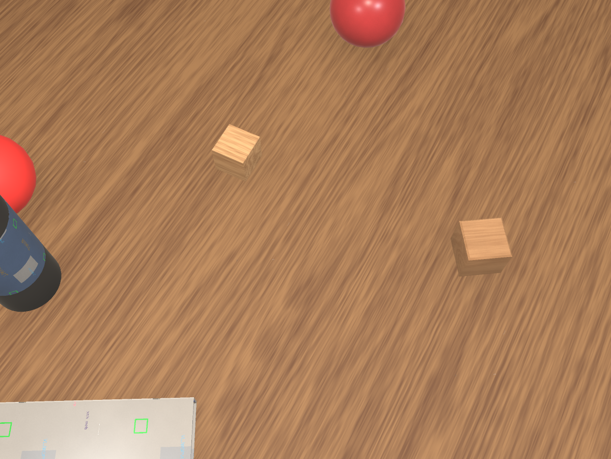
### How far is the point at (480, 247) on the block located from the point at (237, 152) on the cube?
Approx. 9.5 inches.

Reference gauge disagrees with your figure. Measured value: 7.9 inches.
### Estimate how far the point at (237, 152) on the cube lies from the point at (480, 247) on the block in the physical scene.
7.9 inches.

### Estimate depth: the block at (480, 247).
Approx. 17.9 inches.

